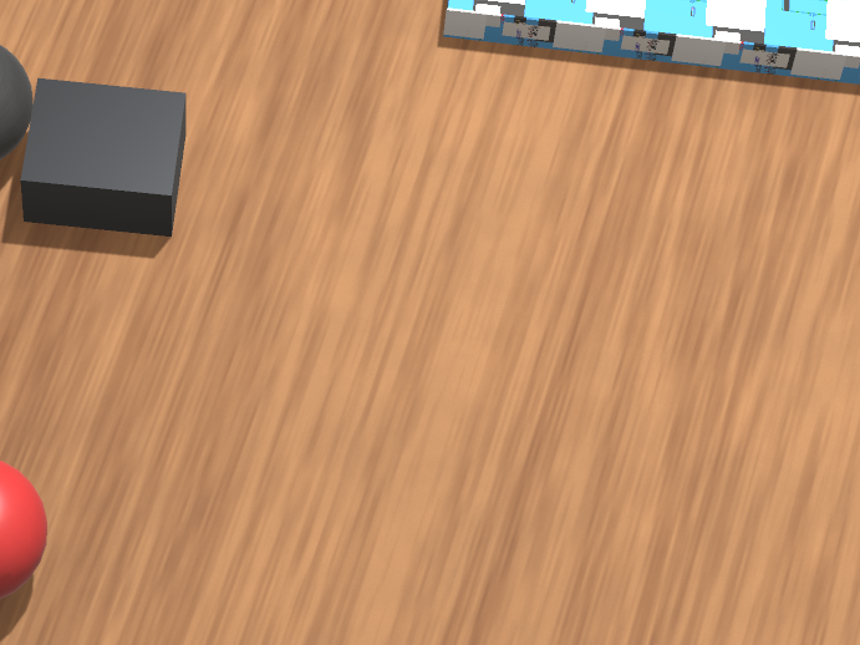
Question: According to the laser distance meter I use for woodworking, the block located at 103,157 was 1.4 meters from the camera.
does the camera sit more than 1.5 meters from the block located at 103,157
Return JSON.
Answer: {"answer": false}

